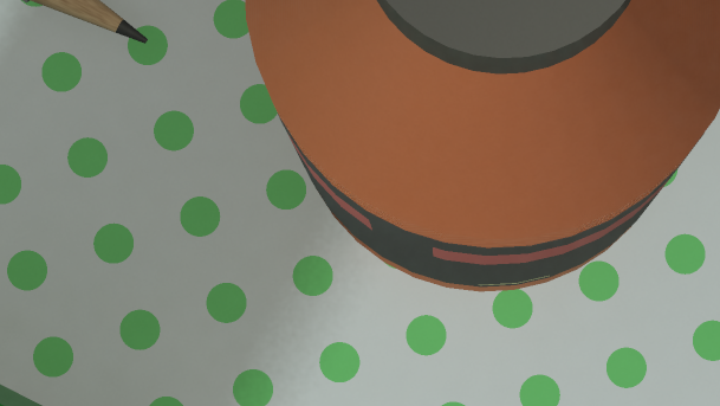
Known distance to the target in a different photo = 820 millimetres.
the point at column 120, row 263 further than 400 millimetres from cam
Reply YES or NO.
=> YES.
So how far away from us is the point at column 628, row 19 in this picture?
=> 336 millimetres.
